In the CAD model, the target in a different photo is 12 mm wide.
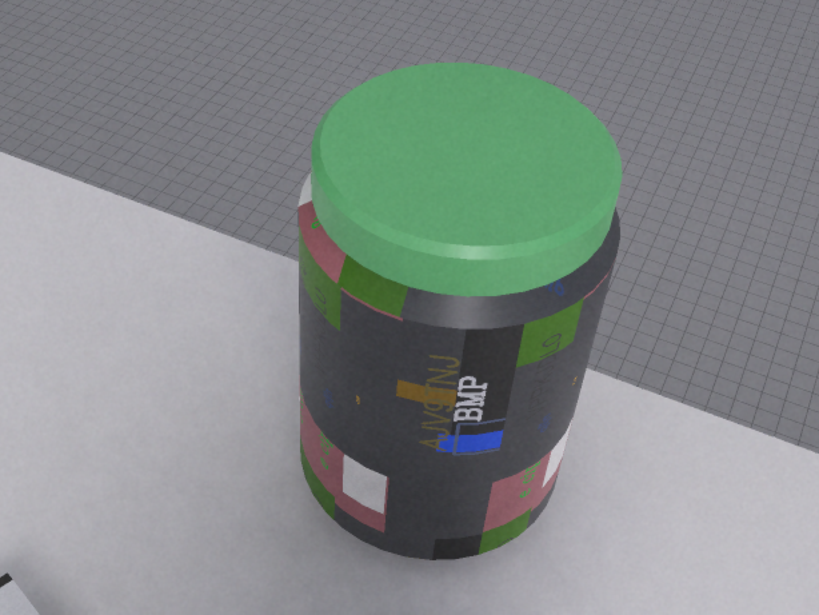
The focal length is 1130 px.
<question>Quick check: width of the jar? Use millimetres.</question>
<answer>72</answer>
